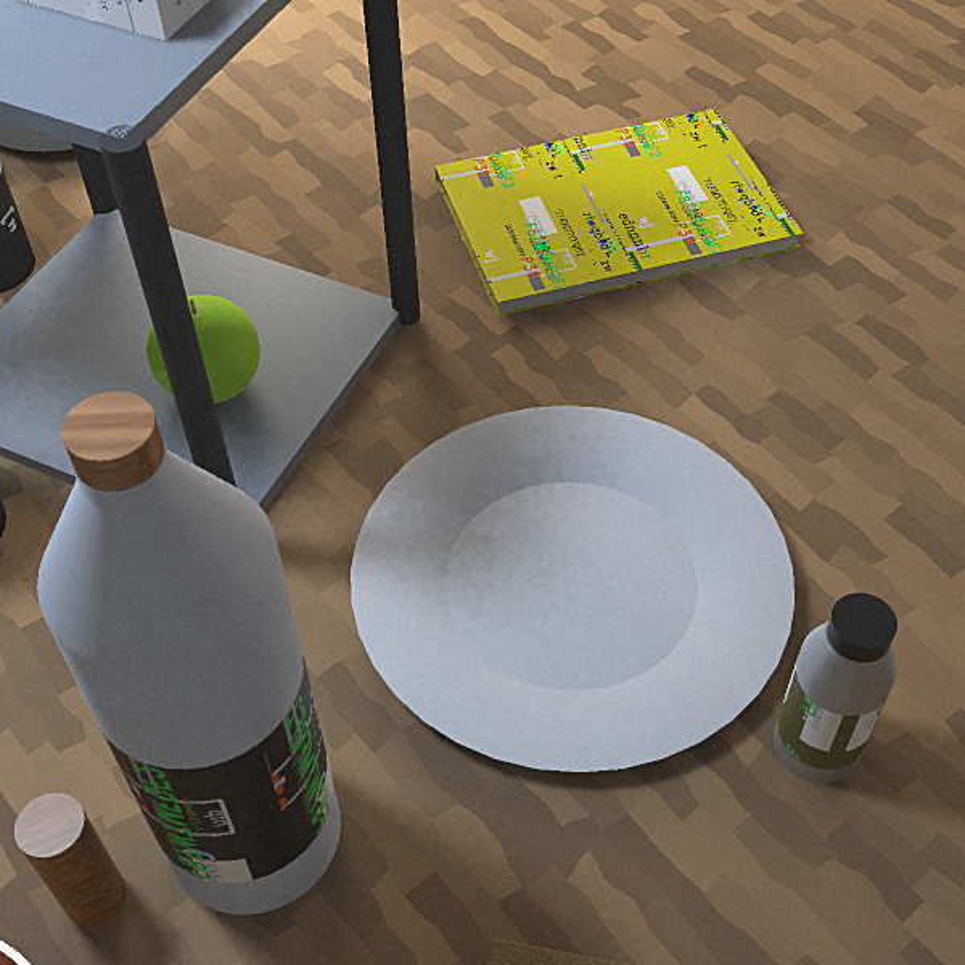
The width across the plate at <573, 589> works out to 25 centimeters.
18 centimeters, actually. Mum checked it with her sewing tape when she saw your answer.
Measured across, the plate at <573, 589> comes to 18 centimeters.
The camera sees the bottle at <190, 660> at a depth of 33 centimeters.
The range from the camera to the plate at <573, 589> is 54 centimeters.
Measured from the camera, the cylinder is 42 centimeters away.
